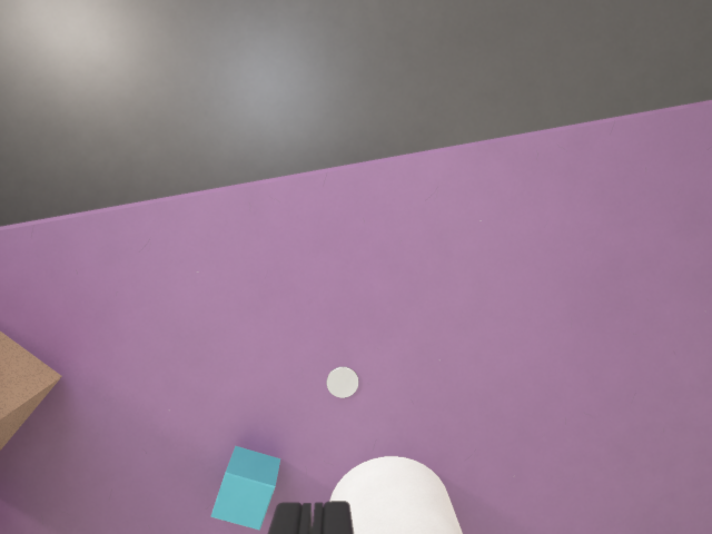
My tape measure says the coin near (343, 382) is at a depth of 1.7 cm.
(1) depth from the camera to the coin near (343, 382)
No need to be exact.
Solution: Roughly 27 cm. The 1.7 cm figure must have the wrong number or unit.
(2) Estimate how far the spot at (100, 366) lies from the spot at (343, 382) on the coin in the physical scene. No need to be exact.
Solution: ~13 cm
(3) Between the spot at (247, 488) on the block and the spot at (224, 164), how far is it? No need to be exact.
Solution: ~88 cm
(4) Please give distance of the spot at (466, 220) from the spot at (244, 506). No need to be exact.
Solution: ~19 cm
